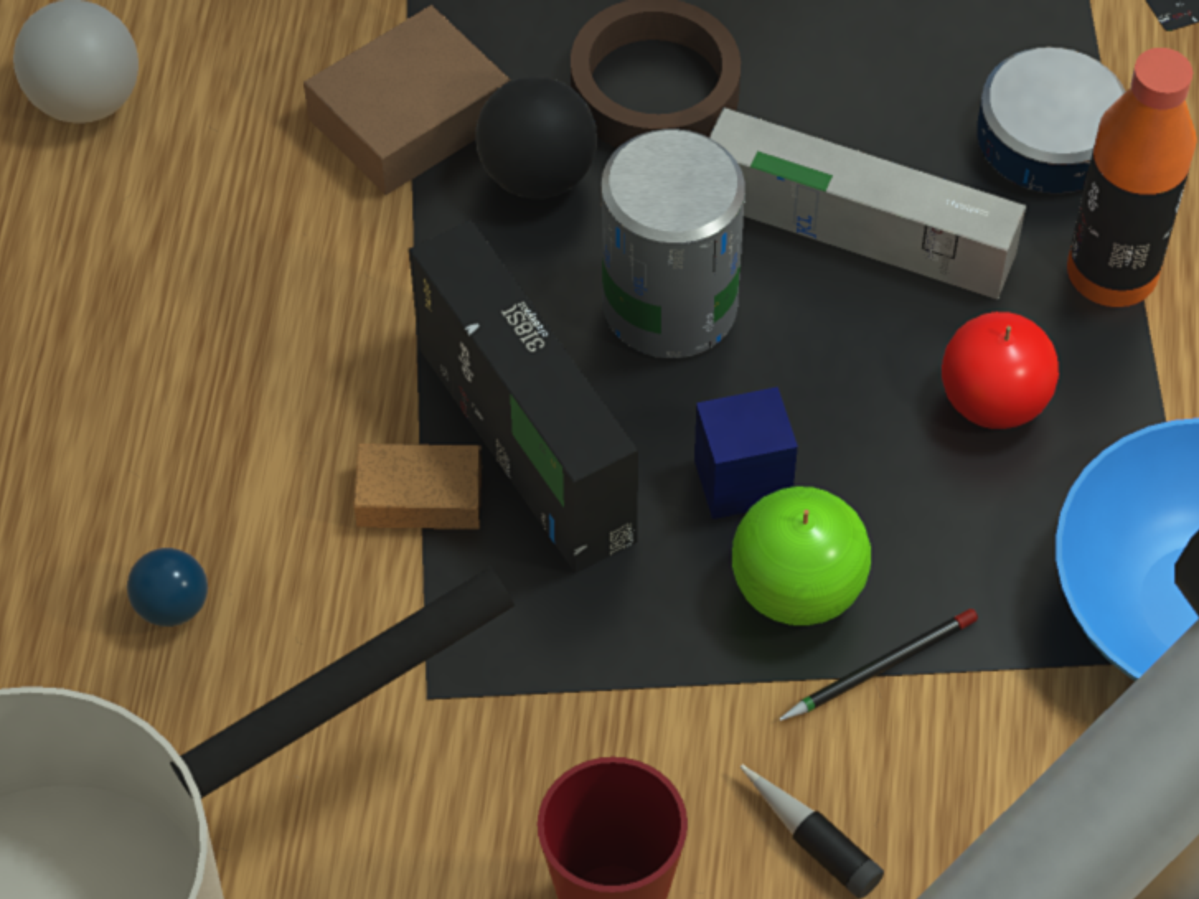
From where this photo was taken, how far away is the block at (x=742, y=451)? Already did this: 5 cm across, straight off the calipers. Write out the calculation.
Physical span ~ 5.0 cm, as given
Endpoints: (695, 463), (795, 443)
Span in the image = sqrt((795 - 695)**2 + (463 - 443)**2) = 102 px
Focal length ~ 2800 px
Depth = focal length * physical span / span in the image = 2800 * 5.0 / 102 = 137.3 cm
